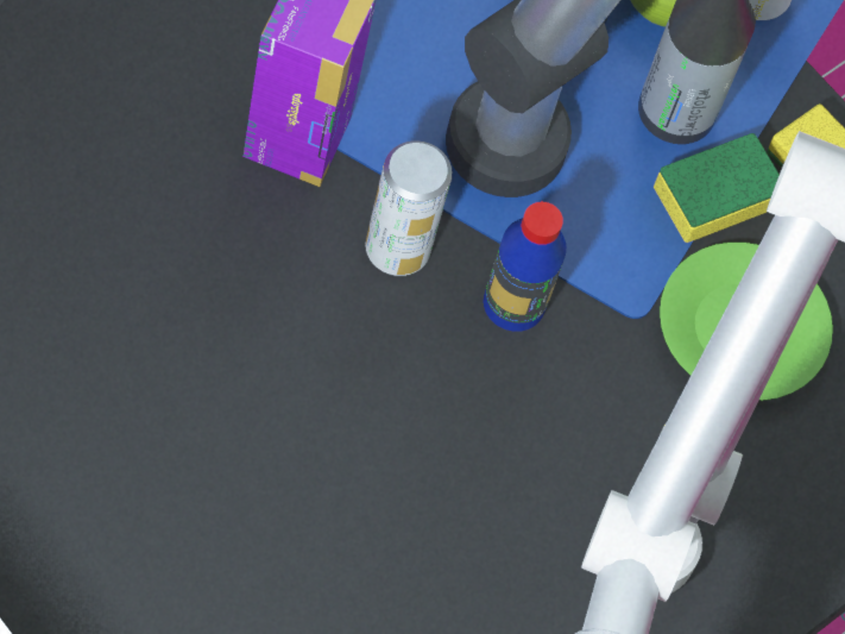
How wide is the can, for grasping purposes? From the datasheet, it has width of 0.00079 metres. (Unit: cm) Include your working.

0.00079 metres can't be right, so I'll go by the picture.
Depth ≈ 228.0 cm
Opposite edges: (376, 200), (440, 216)
Span in pixels = √((440 − 376)² + (216 − 200)²) = 66 px
Focal length ≈ 2940 px
True span = depth × span in pixels ÷ focal length = 228.0 × 66 ÷ 2940 = 5.1 cm
